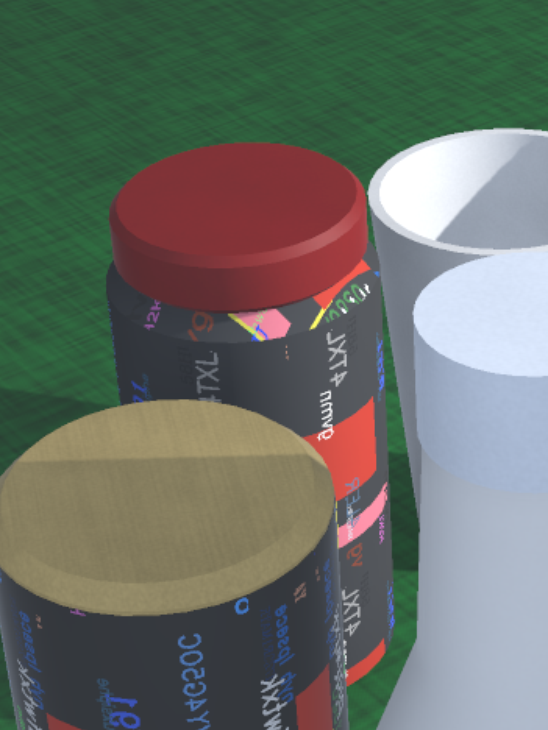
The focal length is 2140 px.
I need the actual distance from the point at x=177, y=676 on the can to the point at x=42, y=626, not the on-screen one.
29 mm.
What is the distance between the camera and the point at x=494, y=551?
268 mm.
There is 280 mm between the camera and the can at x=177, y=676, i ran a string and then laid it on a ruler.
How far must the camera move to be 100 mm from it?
180 mm.
